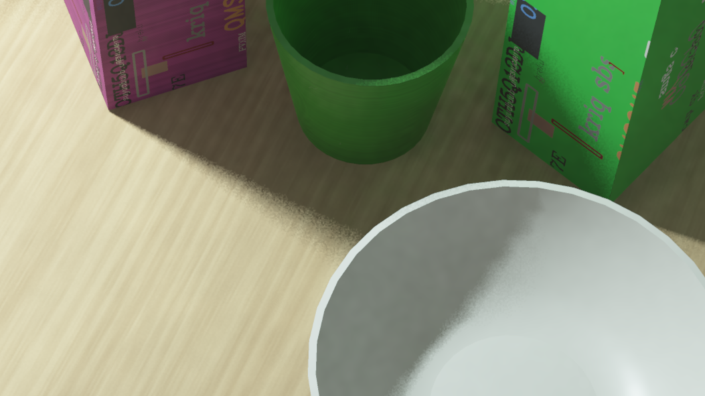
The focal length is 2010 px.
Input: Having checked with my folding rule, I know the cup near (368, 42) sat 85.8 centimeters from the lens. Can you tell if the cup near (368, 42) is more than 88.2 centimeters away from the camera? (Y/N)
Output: N
